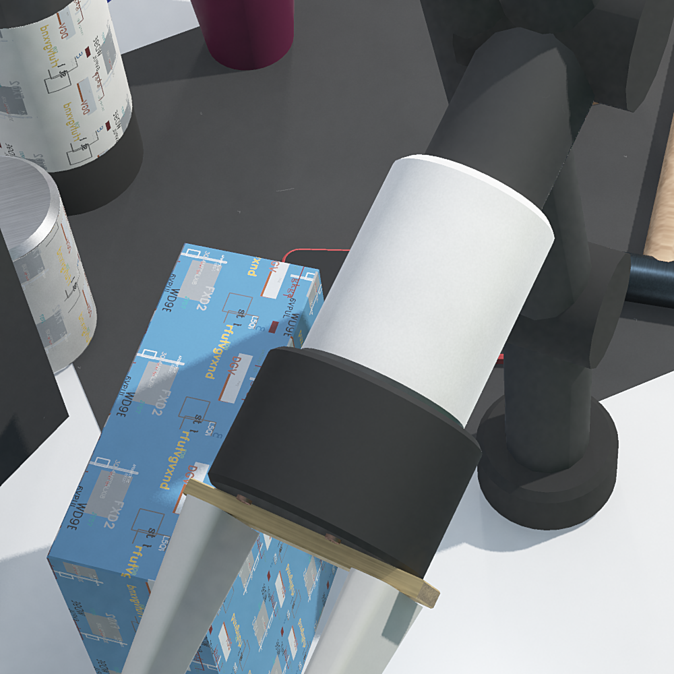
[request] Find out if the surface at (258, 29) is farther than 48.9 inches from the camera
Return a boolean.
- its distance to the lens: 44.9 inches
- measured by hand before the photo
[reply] False
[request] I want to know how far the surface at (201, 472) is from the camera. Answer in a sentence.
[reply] Seen from the camera, the surface at (201, 472) lies at a depth of 30 inches.
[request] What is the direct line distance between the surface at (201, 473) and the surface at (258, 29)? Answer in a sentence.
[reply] From the surface at (201, 473) to the surface at (258, 29) it is 17.6 inches.
